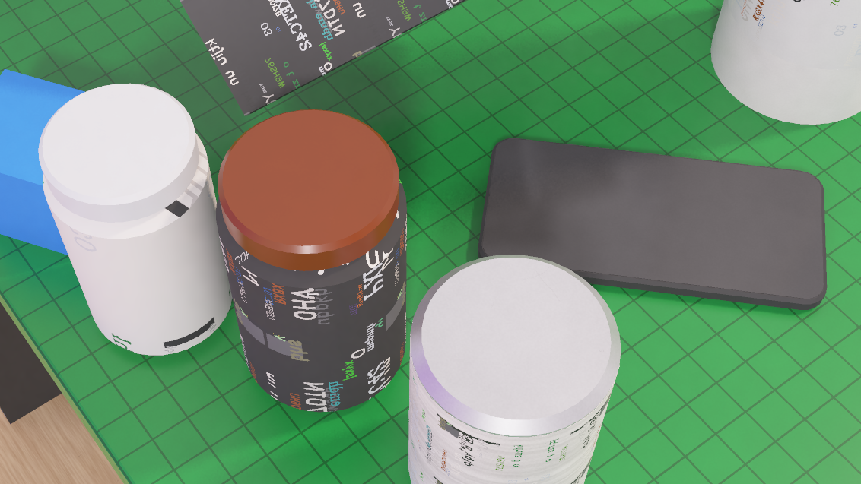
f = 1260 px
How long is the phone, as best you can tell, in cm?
It's 15.8 cm long.

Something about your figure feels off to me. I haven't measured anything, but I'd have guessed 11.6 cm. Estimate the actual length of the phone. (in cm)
It's about 15.8 cm long.

